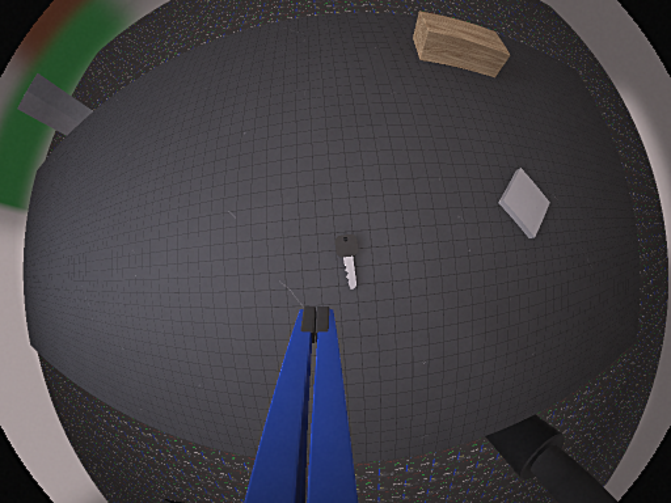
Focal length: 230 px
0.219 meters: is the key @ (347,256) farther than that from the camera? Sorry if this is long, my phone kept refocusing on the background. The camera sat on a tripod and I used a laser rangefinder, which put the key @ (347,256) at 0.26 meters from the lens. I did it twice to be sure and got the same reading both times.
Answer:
Yep.
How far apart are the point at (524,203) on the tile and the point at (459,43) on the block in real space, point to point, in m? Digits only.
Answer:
0.269
